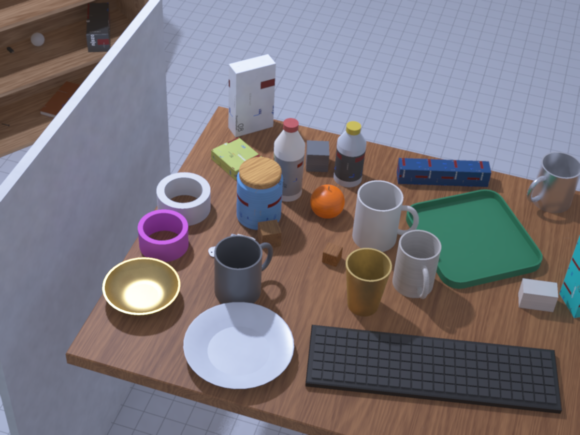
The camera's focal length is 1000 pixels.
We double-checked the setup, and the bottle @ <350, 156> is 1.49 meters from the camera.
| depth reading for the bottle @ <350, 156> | 1.49 meters |
